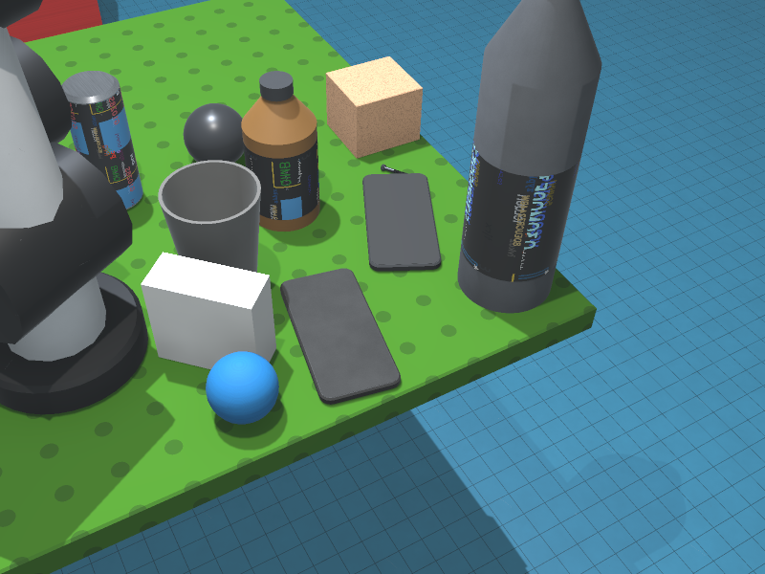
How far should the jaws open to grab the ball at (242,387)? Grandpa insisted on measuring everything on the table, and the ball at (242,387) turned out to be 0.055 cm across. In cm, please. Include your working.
0.055 cm can't be right, so I'll go by the picture.
Distance from the camera ≈ 66.2 cm
Opposite edges: (206, 387), (278, 387)
Size in pixels = 278 - 206 = 72 px
Focal length ≈ 860 px
Real size = distance from the camera * size in pixels / focal length = 66.2 * 72 / 860 = 5.5 cm
